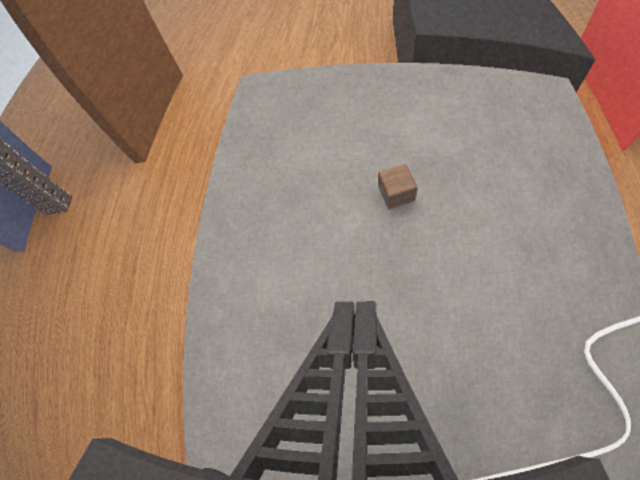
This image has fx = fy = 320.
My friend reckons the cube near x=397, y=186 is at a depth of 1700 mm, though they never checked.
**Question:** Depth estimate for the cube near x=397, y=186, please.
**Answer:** It's 289 mm away.

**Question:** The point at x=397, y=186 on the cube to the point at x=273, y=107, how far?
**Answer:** The distance is about 214 mm.

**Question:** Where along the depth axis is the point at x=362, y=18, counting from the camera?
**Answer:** It's about 1442 mm away.

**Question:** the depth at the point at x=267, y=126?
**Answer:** Approximately 384 mm.

